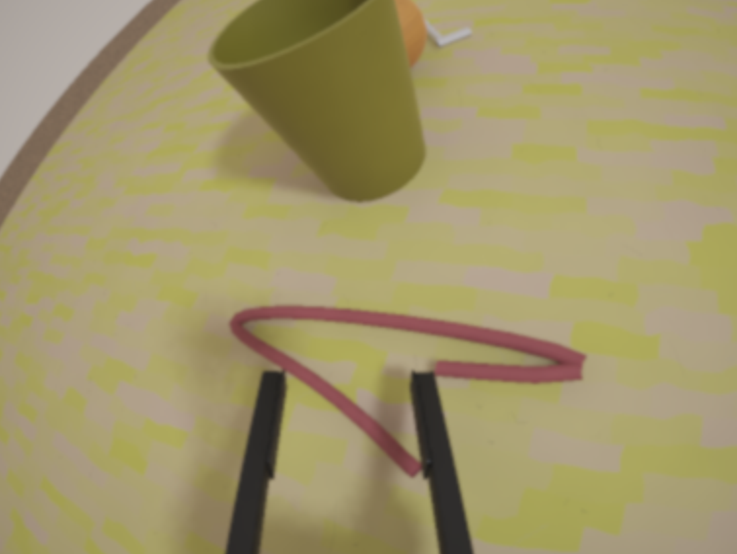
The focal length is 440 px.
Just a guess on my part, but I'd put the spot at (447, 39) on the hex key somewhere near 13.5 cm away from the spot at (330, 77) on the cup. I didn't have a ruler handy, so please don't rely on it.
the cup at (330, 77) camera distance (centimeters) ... 15.9
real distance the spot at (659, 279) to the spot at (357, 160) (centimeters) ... 14.7
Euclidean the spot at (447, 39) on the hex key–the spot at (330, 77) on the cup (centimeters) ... 17.3
